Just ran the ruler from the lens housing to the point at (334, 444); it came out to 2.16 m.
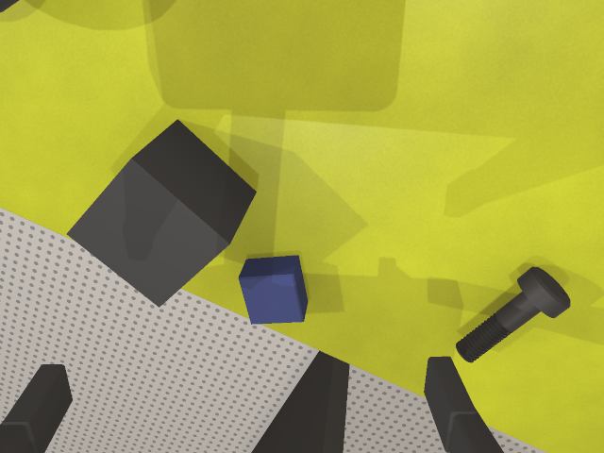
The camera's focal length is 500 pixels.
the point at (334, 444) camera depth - 2.16 m.
